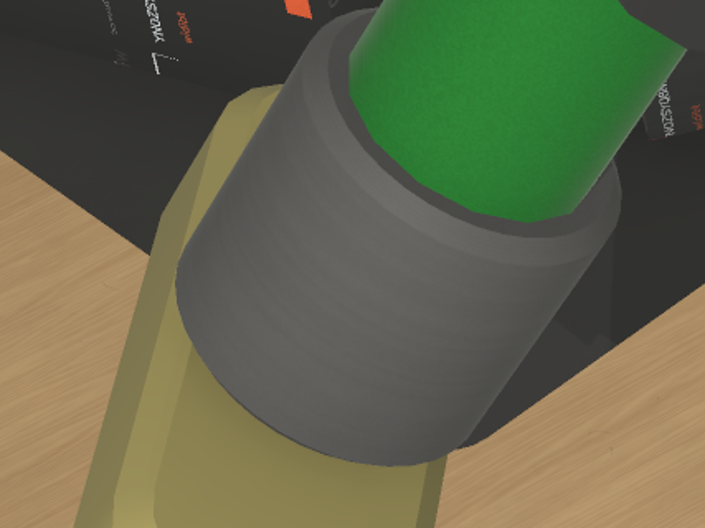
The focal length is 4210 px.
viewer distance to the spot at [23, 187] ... 228.8 cm
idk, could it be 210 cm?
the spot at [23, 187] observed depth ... 228.8 cm
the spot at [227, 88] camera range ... 114.5 cm
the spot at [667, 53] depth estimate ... 61.5 cm
